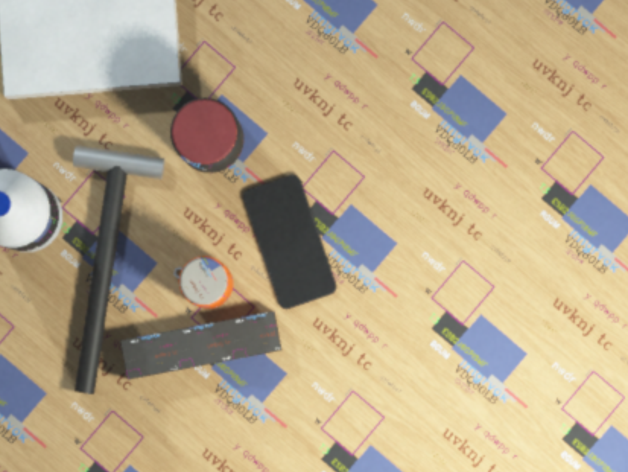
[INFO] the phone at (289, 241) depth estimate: 4.03 meters
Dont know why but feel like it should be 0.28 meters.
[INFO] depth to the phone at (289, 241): 4.03 meters
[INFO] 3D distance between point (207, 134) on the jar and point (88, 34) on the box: 0.22 meters
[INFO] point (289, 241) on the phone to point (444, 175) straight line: 0.21 meters
